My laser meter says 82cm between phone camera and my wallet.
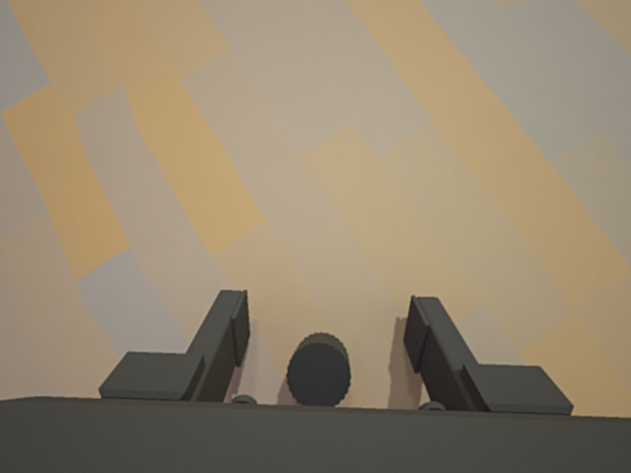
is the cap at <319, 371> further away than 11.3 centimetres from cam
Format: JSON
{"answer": false}
